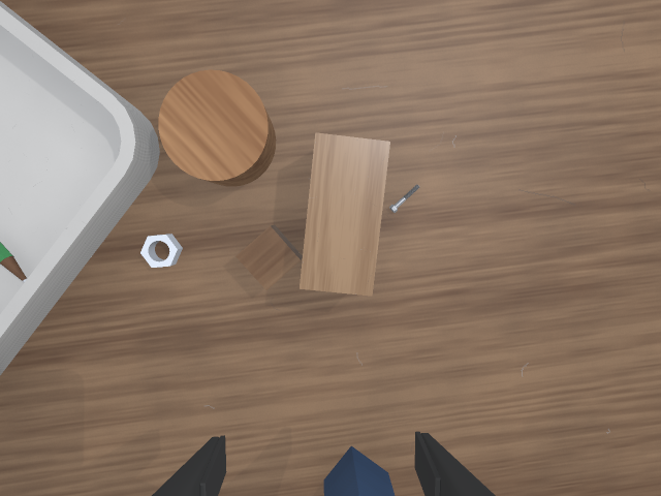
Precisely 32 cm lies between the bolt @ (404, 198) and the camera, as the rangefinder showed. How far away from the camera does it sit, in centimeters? Depth: 32 cm.
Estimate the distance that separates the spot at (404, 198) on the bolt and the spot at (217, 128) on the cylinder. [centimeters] It comes to 14.9 cm.
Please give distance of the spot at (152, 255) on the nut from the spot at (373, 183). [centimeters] I get 18 cm.
